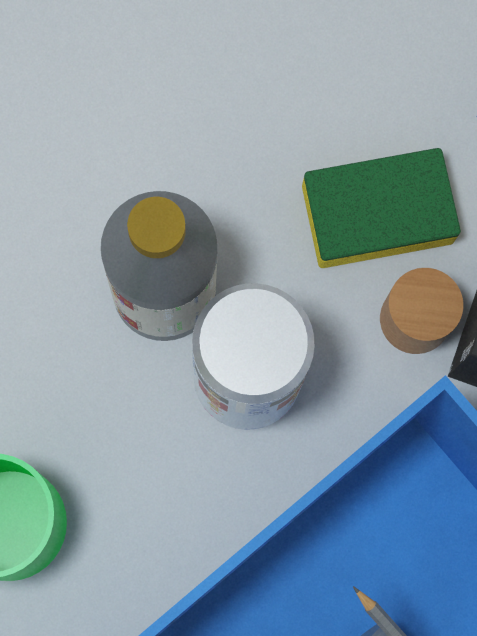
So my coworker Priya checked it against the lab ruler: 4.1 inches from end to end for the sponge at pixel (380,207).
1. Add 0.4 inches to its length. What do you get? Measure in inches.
4.5
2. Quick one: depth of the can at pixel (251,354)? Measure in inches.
36.5
